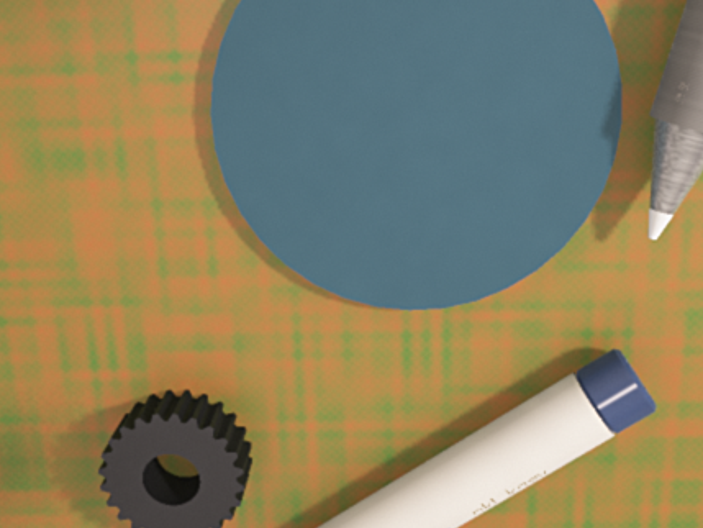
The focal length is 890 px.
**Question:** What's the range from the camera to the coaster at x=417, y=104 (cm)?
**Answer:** ~19.8 centimeters.

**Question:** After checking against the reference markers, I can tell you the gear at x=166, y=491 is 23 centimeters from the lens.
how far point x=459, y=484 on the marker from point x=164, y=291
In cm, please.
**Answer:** ~8.6 centimeters.

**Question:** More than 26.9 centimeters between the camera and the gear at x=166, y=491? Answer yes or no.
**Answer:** No.

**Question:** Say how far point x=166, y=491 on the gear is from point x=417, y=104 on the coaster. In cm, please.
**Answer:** ~11.6 centimeters.

